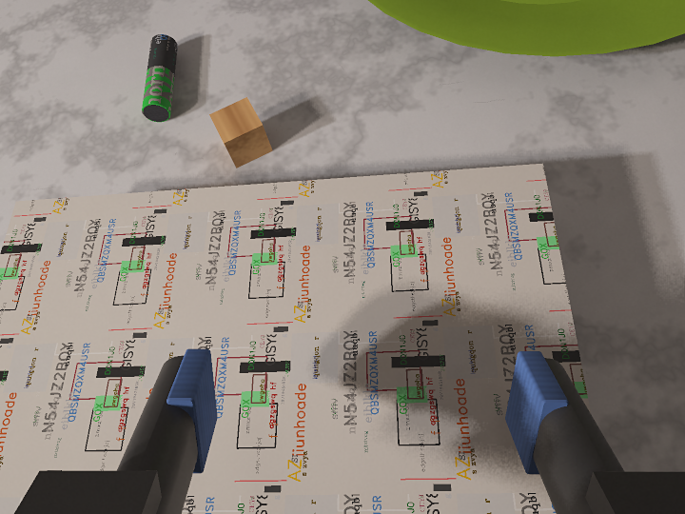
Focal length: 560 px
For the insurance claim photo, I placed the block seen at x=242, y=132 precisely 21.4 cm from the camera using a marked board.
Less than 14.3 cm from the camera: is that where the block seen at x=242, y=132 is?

No.

